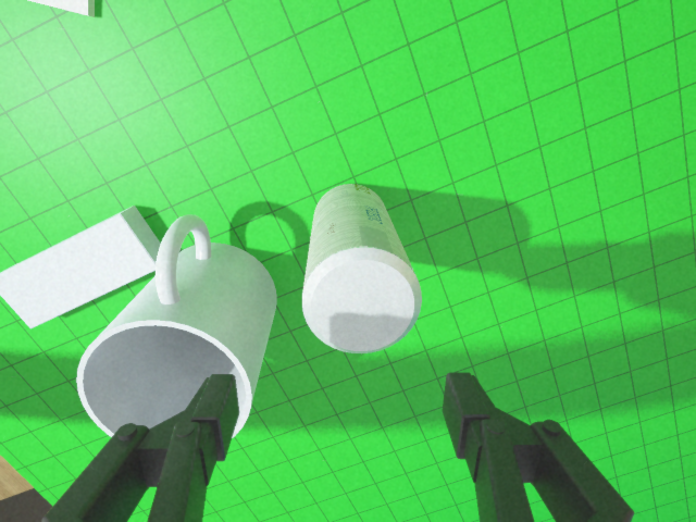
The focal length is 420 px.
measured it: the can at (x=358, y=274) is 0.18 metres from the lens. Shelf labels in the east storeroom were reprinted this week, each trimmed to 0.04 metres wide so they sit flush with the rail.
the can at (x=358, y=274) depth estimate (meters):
0.18
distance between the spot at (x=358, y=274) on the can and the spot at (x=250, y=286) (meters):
0.13
